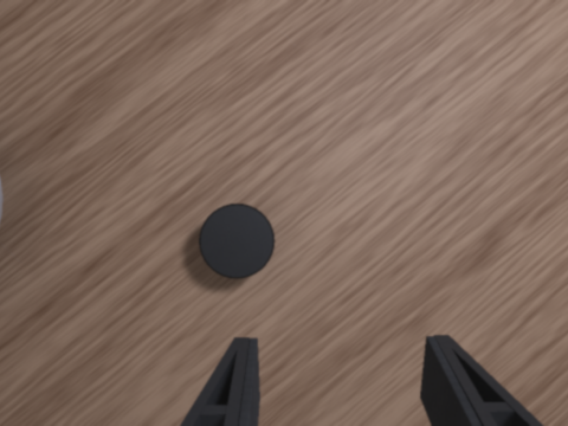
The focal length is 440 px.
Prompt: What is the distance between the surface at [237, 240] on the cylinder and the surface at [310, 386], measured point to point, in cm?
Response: 11.7

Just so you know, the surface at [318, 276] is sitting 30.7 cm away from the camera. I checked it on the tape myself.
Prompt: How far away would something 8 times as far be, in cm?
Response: 245.6

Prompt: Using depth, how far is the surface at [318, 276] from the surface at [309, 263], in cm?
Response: 1.1

